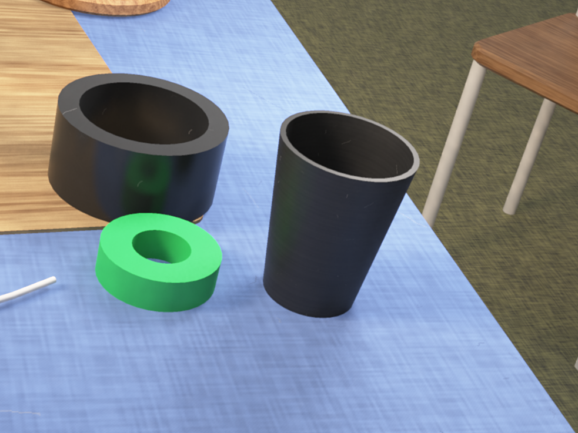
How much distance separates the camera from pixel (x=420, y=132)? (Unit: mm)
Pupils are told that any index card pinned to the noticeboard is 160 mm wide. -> Approximately 2767 mm
